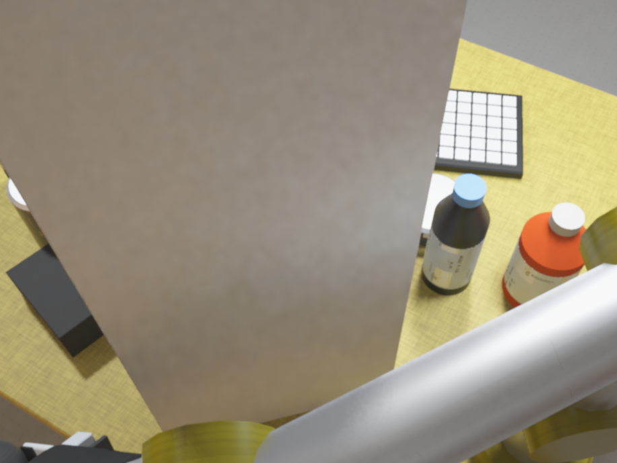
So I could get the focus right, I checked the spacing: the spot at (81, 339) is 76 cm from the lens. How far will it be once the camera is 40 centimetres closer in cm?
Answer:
36 centimetres.
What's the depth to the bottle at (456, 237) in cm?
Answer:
70.6 centimetres.
